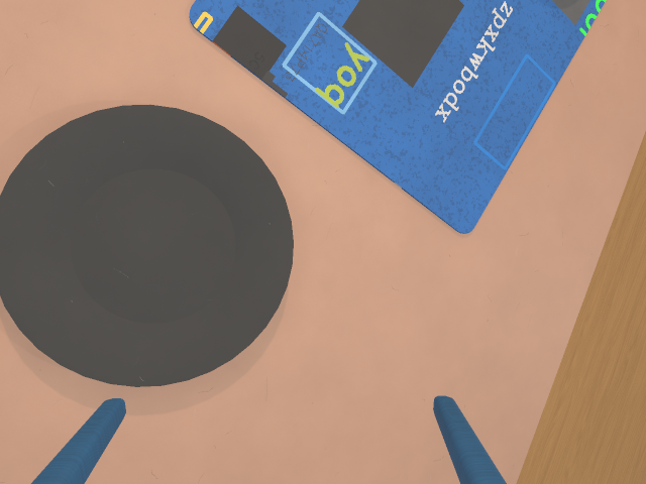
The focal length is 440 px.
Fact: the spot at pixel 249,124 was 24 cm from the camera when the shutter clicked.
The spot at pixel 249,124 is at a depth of 24 cm.
